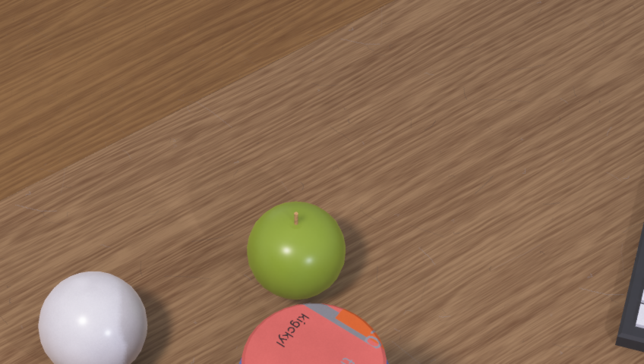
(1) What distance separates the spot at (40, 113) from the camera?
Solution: Approximately 2.195 meters
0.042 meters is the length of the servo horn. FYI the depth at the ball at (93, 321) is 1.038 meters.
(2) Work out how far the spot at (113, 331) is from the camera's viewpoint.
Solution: Approximately 1.042 meters
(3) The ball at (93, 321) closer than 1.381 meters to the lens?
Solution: Yes
